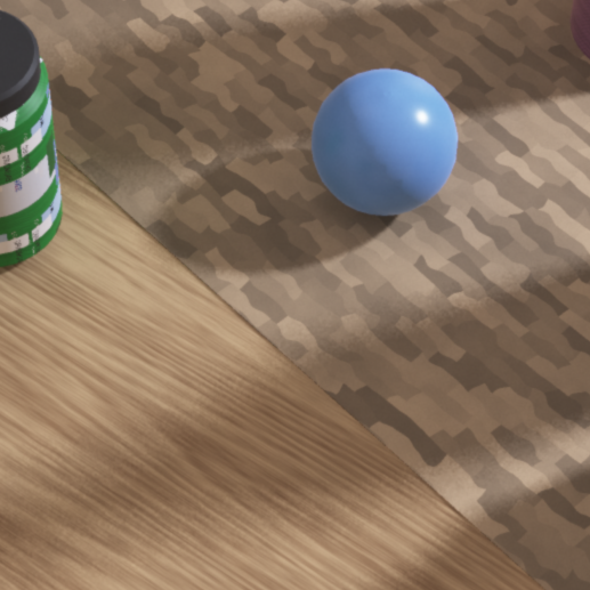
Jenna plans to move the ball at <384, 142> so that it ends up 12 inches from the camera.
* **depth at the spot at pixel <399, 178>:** 44 inches
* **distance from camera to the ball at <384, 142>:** 44 inches
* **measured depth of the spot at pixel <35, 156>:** 43 inches
